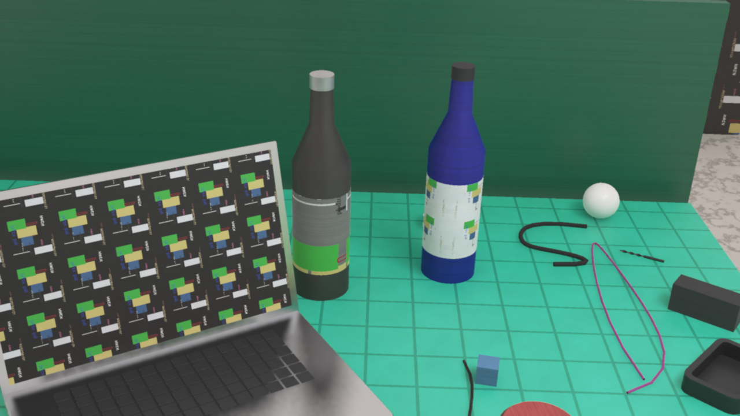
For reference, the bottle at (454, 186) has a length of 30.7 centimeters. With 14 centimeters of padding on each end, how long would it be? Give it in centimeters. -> It works out to 58.7 centimeters.
